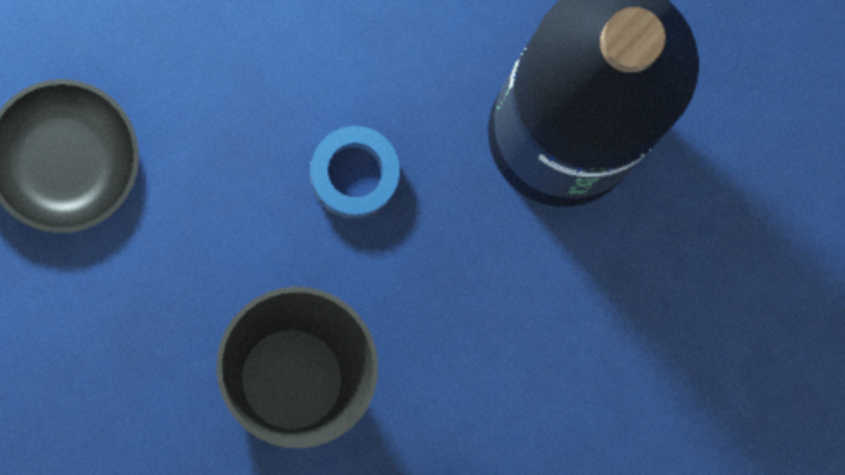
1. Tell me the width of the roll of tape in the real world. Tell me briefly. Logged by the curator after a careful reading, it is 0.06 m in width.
0.06 m, as you mentioned.
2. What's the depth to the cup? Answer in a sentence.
The camera is 2.51 m from the cup.
